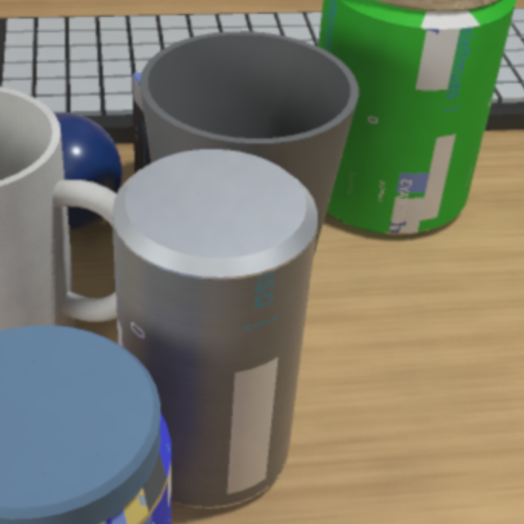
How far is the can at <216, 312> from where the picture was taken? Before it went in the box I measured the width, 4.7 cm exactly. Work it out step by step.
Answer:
Physical size ≈ 4.7 cm (your figure)
Edge pixels: (117, 329), (304, 329)
Apparent size = 304 - 117 = 187 px
Focal length ≈ 1010 px
Distance from the camera = focal length * physical size / apparent size = 1010 * 4.7 / 187 = 25.4 cm
